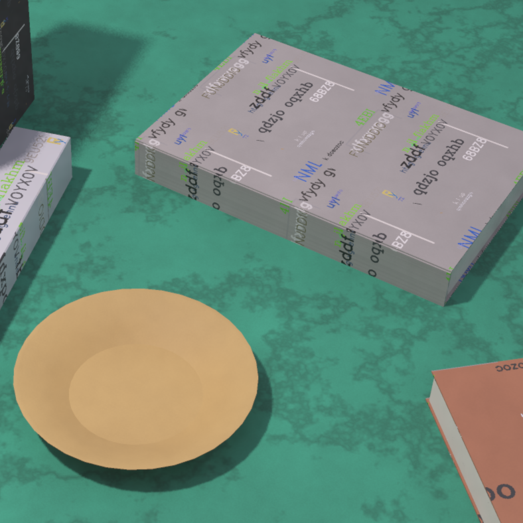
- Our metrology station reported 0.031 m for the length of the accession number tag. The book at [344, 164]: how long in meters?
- 0.24 m
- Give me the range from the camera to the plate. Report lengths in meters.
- 0.801 m
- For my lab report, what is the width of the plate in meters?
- 0.141 m
